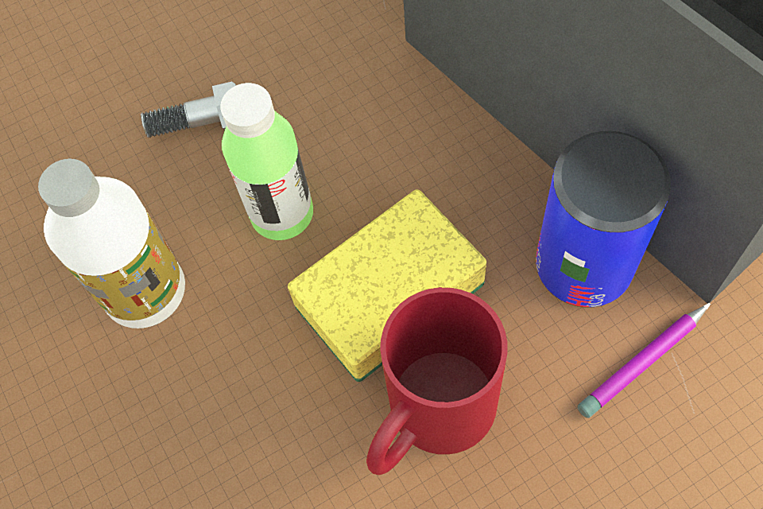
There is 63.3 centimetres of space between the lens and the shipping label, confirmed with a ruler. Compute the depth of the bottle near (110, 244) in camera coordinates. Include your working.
True size ~ 5.8 cm
Endpoints: (71, 273), (145, 210)
Apparent size = sqrt((145 - 71)**2 + (273 - 210)**2) = 97 px
Focal length ~ 960 px
Depth = focal length * true size / apparent size = 960 * 5.8 / 97 = 57.4 cm
